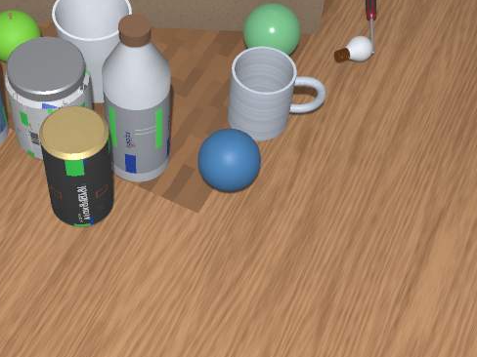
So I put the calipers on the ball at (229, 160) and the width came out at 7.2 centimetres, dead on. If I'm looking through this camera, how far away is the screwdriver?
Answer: 124 centimetres
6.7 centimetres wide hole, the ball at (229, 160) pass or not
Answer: no
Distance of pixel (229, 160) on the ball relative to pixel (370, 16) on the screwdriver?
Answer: 36.3 centimetres
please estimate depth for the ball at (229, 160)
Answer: 102.8 centimetres
